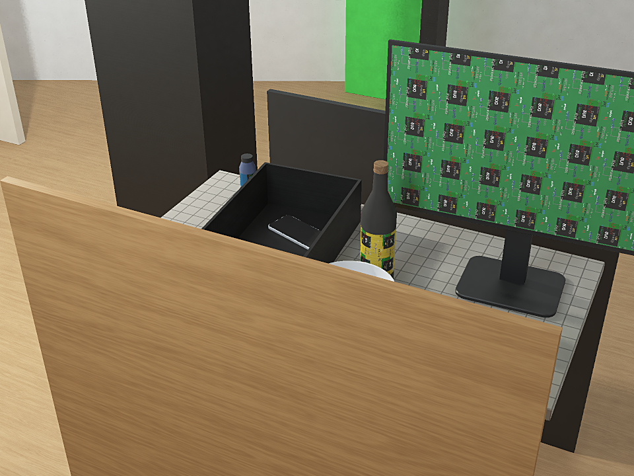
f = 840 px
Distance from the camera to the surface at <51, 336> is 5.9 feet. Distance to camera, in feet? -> 5.9
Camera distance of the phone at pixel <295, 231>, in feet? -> 6.7
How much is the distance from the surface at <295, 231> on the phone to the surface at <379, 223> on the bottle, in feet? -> 1.1
